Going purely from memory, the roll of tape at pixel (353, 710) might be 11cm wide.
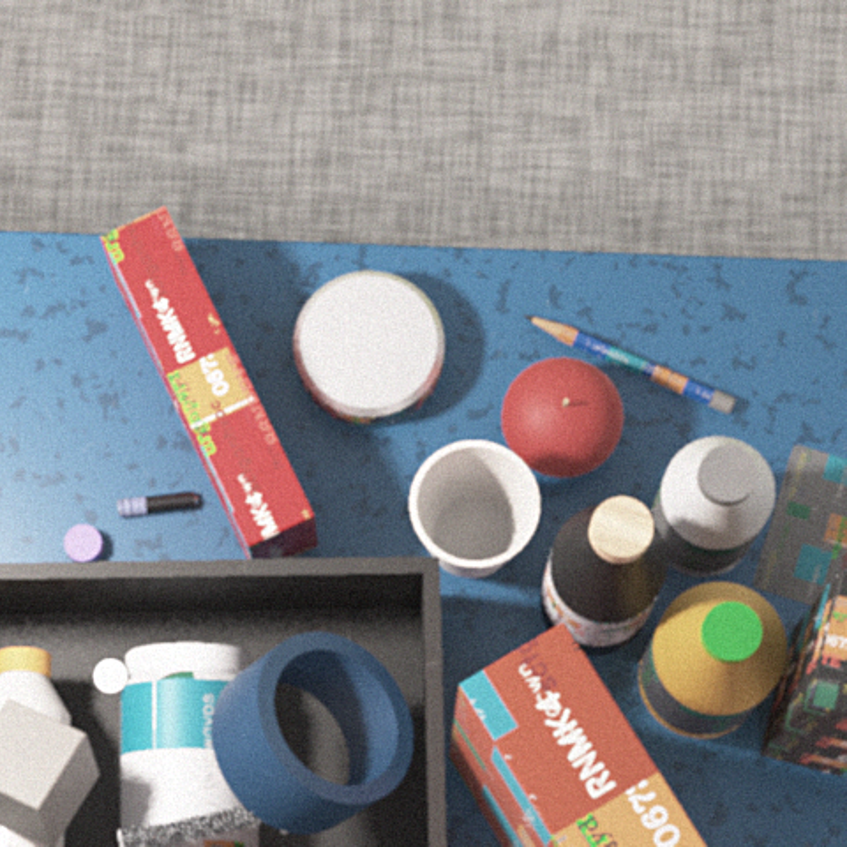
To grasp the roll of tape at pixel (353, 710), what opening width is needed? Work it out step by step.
Depth ≈ 164.0 cm
Endpoints: (229, 788), (392, 679)
Apparent size = sqrt((392 - 229)^2 + (788 - 679)^2) = 196 px
Focal length ≈ 3120 px
True size = depth * apparent size / focal length = 164.0 * 196 / 3120 = 10.3 cm
